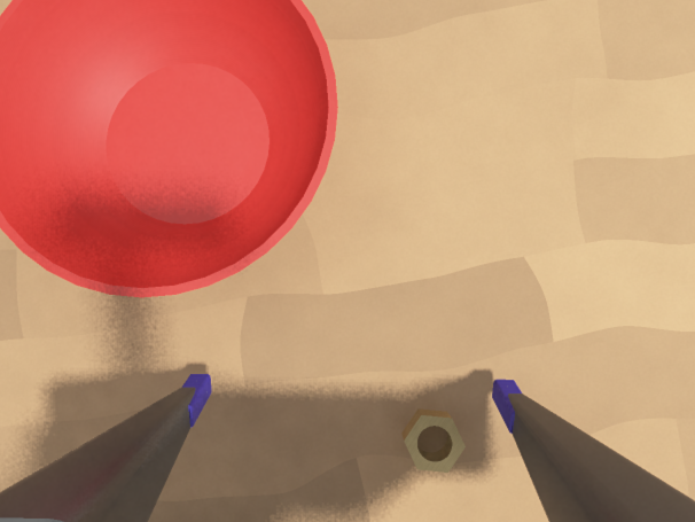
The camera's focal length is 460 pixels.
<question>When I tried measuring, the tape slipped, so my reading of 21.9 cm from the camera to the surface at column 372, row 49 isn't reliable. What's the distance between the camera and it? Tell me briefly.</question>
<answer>It's about 19.1 cm away.</answer>
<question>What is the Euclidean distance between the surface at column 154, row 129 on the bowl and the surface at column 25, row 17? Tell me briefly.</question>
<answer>5.3 cm</answer>
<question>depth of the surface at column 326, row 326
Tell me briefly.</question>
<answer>Looks like 18.3 cm.</answer>
